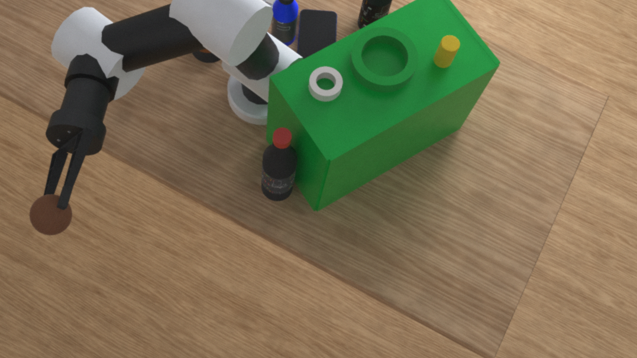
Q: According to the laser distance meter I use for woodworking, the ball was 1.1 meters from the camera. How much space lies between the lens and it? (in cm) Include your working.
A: Depth = 110.0 cm (your figure)
There's nothing to calculate: the depth is 110.0 cm.
